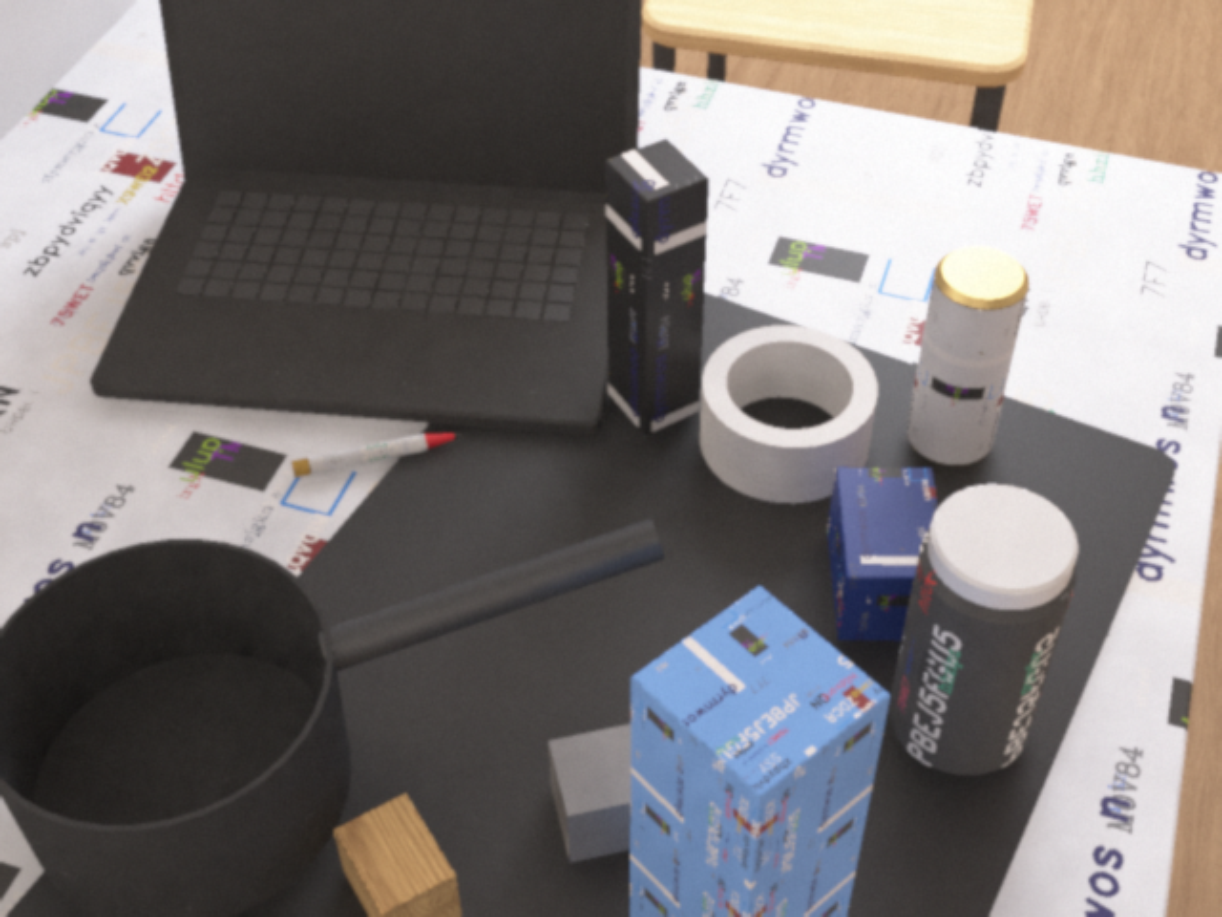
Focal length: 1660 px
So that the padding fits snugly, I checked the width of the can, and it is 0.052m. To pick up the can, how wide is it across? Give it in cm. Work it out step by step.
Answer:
Physical size = 5.2 cm (as stated)
No estimate is needed, so the answer is 5.2 cm.
